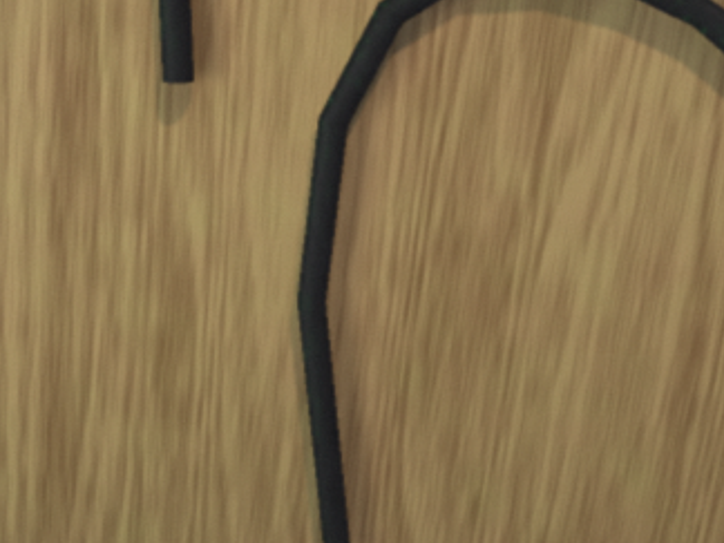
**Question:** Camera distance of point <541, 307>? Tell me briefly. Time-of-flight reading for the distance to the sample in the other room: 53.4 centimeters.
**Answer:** Somewhere near 27.5 centimeters.

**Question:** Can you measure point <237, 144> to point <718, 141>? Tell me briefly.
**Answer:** 10.5 centimeters or so.

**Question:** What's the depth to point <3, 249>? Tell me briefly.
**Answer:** I'd estimate 27.9 centimeters.

